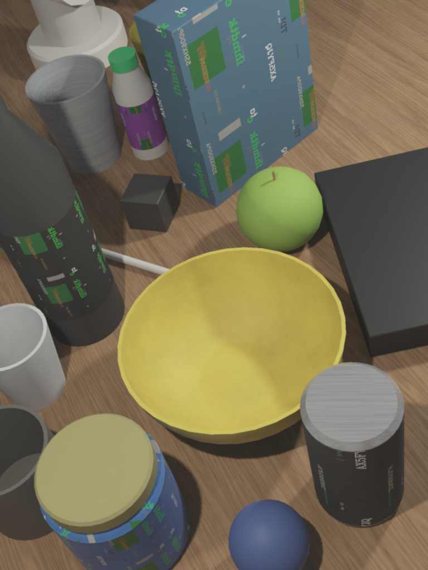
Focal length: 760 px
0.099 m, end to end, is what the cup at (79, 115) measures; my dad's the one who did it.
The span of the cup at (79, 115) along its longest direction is 0.099 m.
